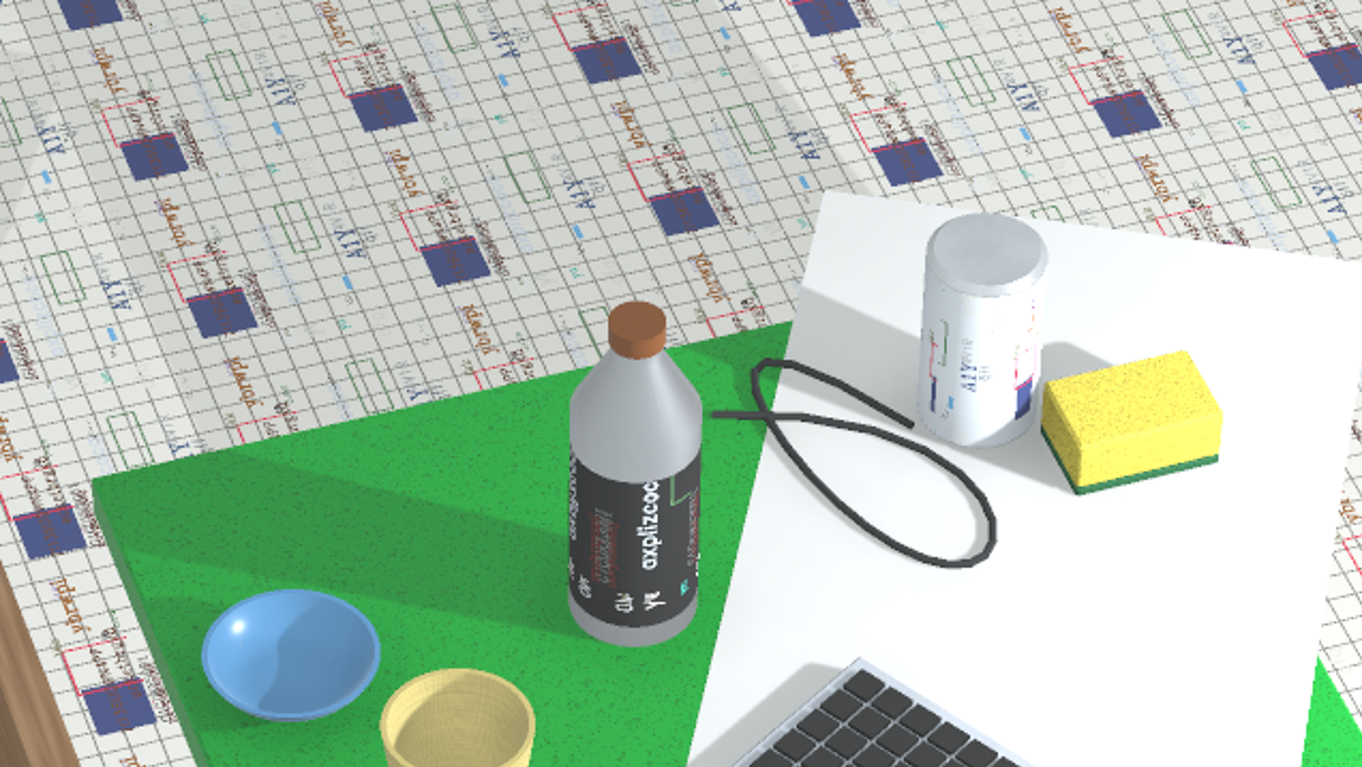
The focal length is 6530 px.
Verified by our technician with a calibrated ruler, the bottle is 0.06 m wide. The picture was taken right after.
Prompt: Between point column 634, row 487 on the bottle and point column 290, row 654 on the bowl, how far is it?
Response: 0.19 m

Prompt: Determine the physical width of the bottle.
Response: 0.06 m

